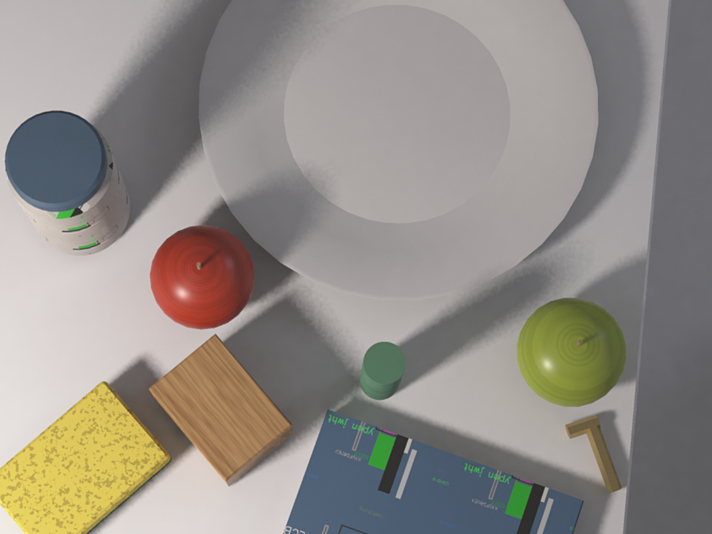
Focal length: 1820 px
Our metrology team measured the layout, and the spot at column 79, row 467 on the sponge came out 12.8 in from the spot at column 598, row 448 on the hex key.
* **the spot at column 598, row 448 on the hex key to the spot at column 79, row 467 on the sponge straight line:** 12.8 in
